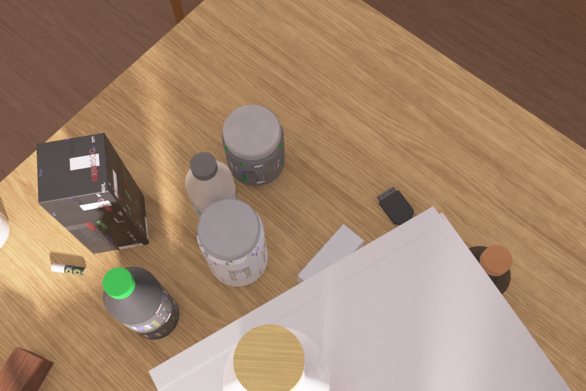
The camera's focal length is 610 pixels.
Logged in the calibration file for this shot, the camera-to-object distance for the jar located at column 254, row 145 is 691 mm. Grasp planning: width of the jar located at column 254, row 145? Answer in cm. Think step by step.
Depth ≈ 69.1 cm, as given
Endpoints: (223, 146), (284, 144)
Size in pixels = √((284 - 223)² + (146 - 144)²) = 61 px
True size = depth × size in pixels / focal length = 69.1 × 61 / 610 = 6.9 cm
